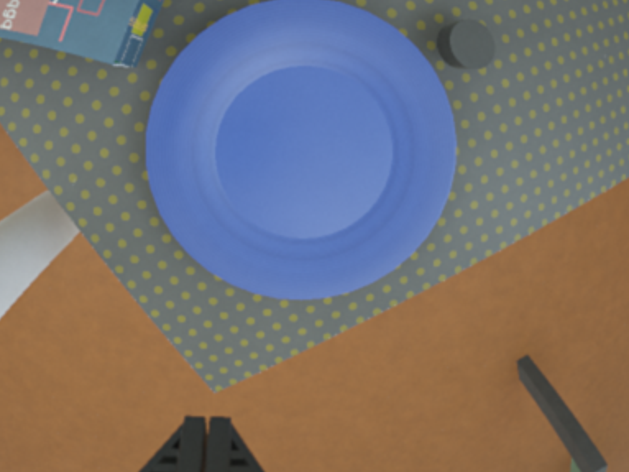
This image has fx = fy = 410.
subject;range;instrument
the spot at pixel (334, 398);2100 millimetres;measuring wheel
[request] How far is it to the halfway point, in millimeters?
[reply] 1050 millimetres.
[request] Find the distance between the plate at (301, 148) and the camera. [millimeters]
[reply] 412 millimetres.
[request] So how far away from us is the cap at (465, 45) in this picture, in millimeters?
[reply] 370 millimetres.
